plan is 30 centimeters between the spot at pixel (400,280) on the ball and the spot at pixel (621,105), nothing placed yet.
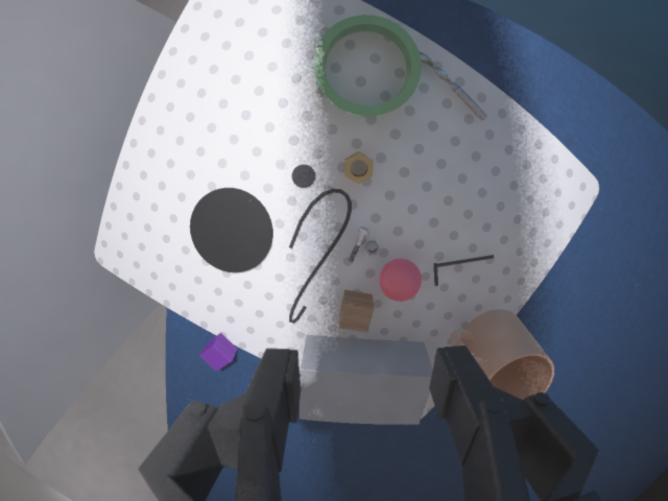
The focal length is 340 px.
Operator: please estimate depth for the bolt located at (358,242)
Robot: The distance between the lens and the bolt located at (358,242) is 33.5 centimeters.
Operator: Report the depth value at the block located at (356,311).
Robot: Measured from the camera, the block located at (356,311) is 33.7 centimeters away.
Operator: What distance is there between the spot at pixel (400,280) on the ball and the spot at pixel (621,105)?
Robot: The vector from the spot at pixel (400,280) on the ball to the spot at pixel (621,105) has a length of 34.2 centimeters.
